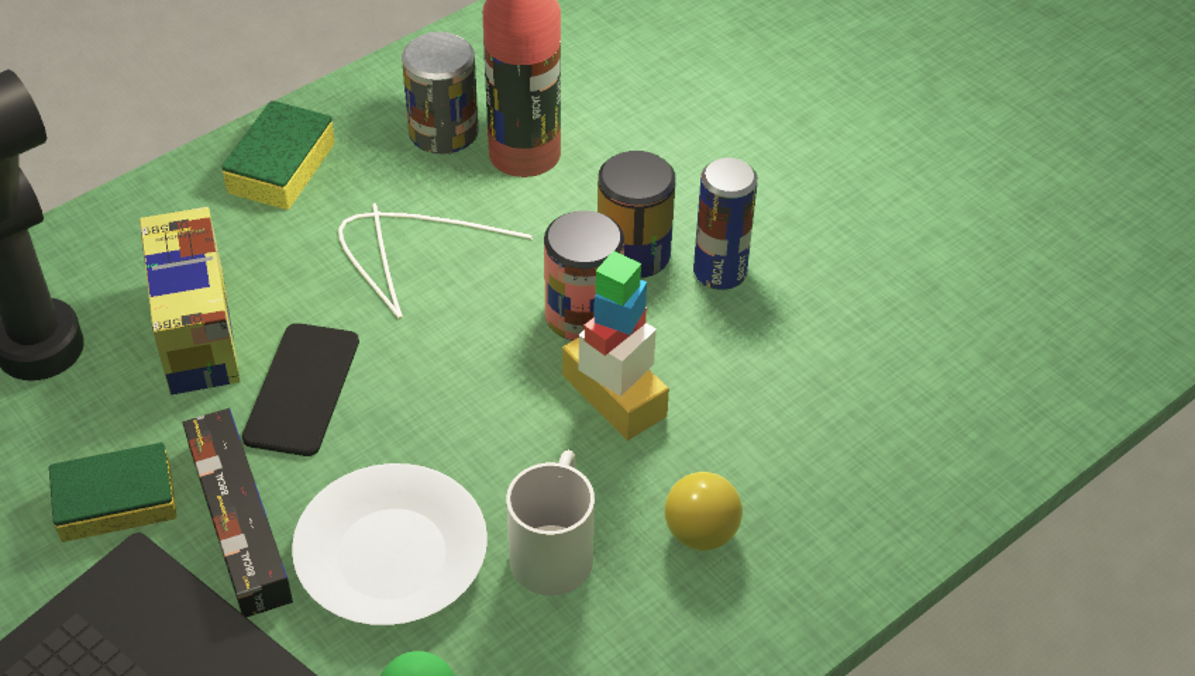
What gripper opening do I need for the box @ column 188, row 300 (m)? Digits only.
0.07
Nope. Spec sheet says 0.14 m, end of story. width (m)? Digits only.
0.14
